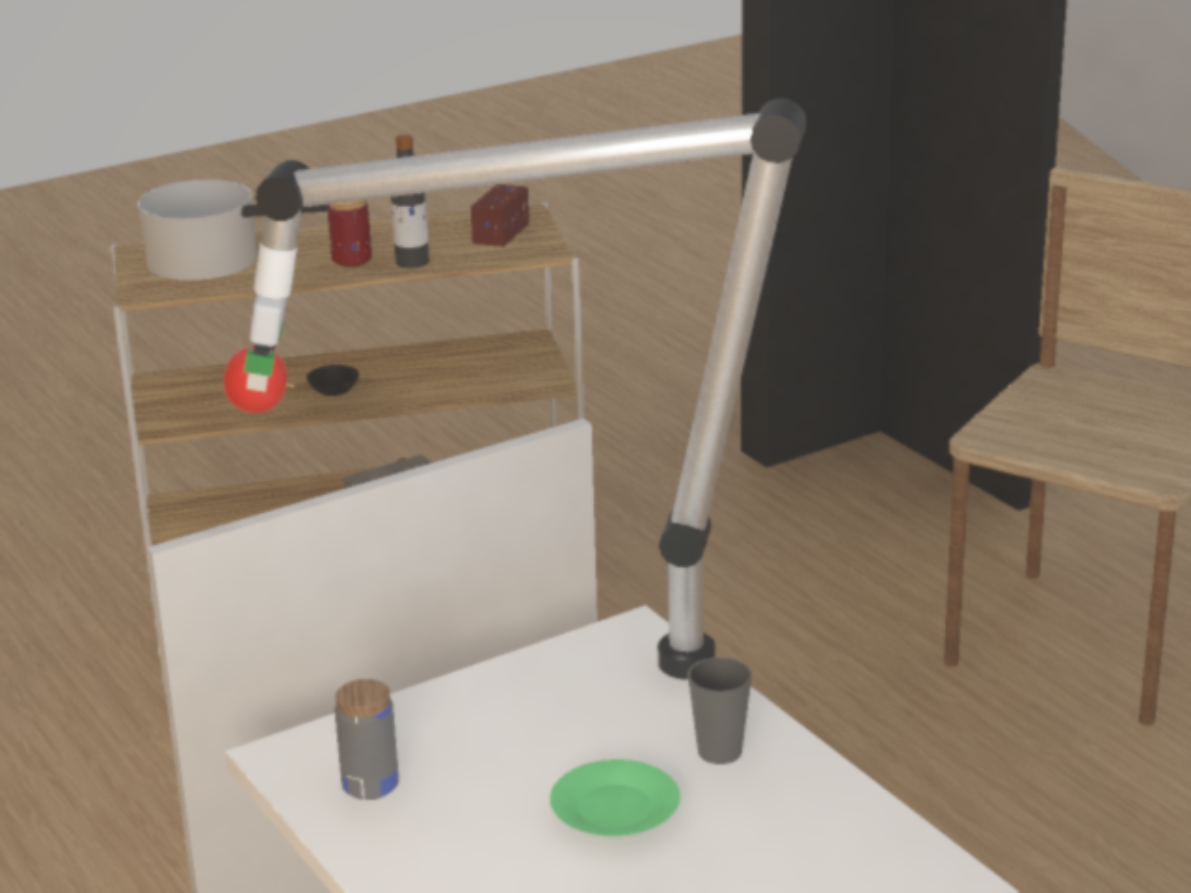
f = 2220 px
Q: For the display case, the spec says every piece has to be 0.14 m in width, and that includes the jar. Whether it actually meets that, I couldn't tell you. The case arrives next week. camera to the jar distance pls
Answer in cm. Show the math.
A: Actual size ≈ 6.6 cm
Edges: (337, 741), (394, 737)
Size in pixels = √((394 - 337)² + (741 - 737)²) = 57 px
Depth = focal length · actual size / size in pixels = 2220 · 6.6 / 57 = 257.1 cm
